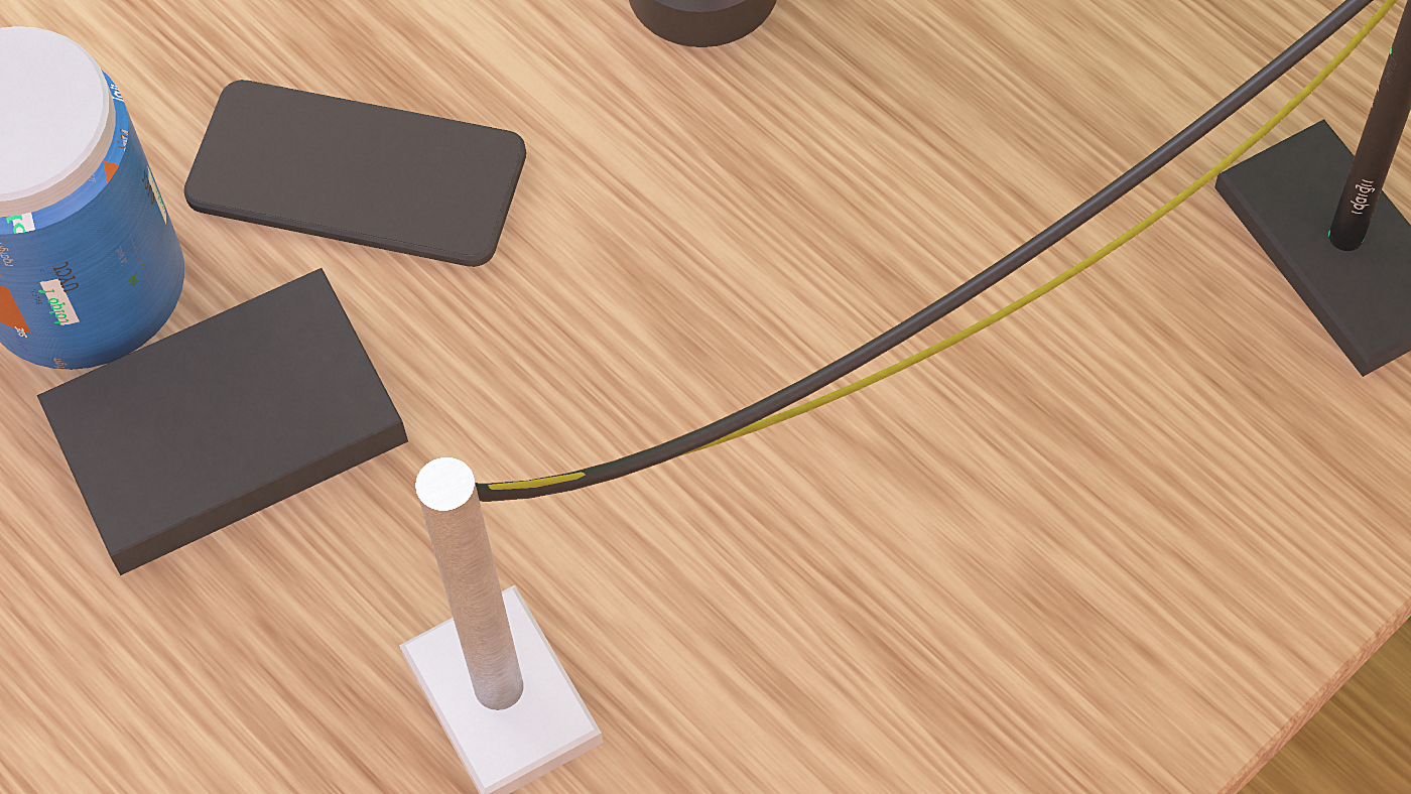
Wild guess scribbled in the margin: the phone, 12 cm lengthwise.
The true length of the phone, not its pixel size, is 14 cm.
